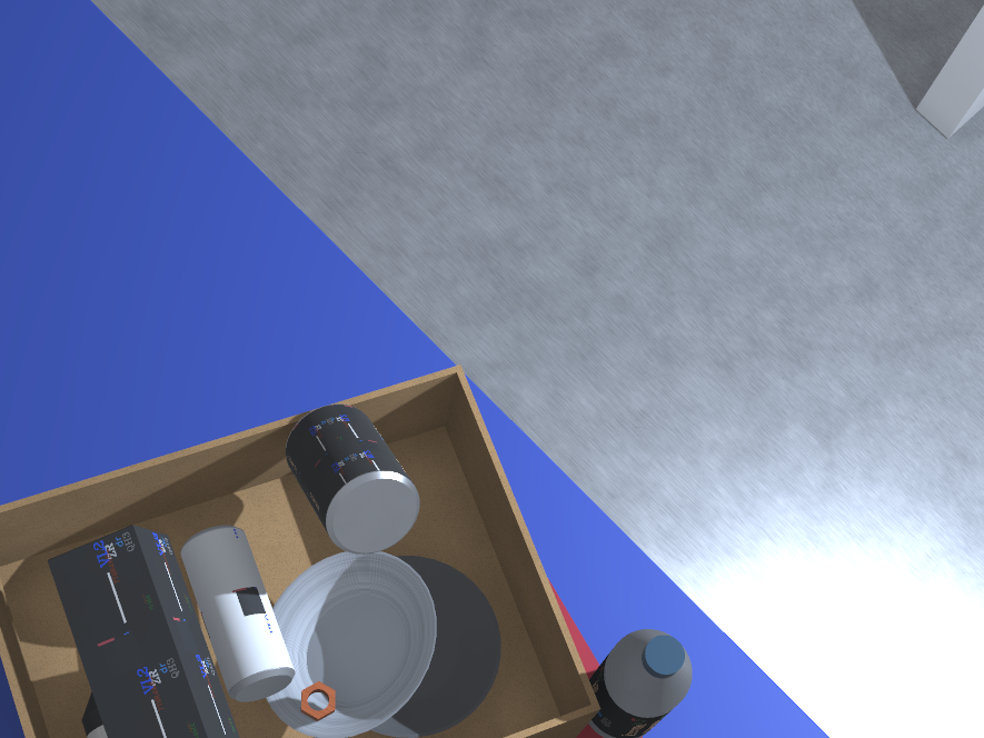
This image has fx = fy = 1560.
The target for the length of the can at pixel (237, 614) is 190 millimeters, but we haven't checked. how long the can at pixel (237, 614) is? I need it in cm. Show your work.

Depth: about 122.2 cm
Opposite edges: (208, 528), (266, 697)
Size in the image = sqrt((266 - 208)^2 + (697 - 528)^2) = 179 px
True size = depth * size in the image / focal length = 122.2 * 179 / 1560 = 14.0 cm
